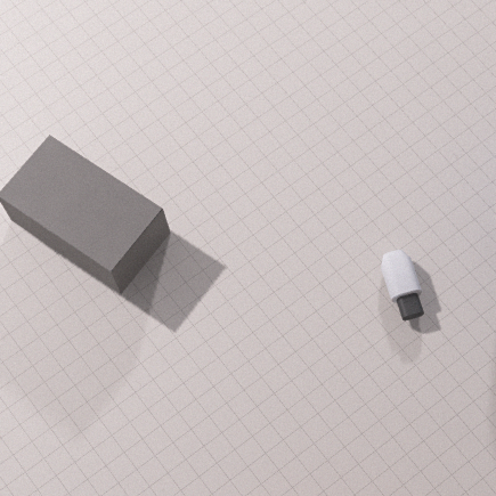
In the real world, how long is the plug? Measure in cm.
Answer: 3.9 centimetres.
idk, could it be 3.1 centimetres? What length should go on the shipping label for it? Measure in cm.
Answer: 3.9 centimetres.
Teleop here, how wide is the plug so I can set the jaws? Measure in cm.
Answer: 1.7 centimetres.
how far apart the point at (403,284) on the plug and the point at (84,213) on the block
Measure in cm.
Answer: 17.6 centimetres.
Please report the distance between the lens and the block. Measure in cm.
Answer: 68.1 centimetres.
